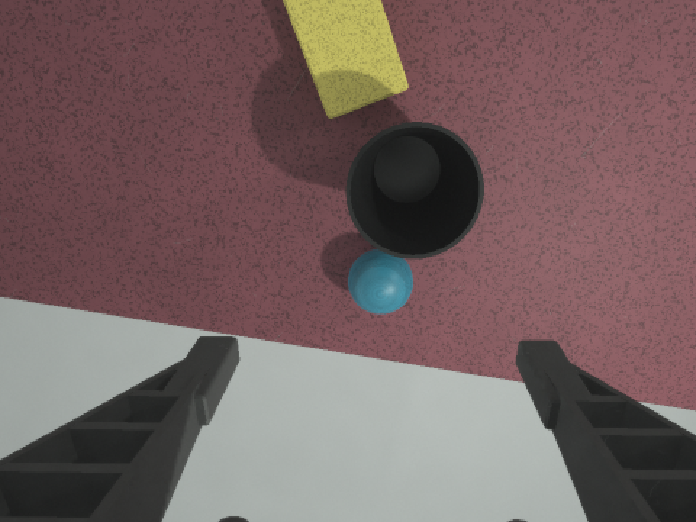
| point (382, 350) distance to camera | 46 cm |
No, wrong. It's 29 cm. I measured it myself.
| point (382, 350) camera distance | 29 cm |
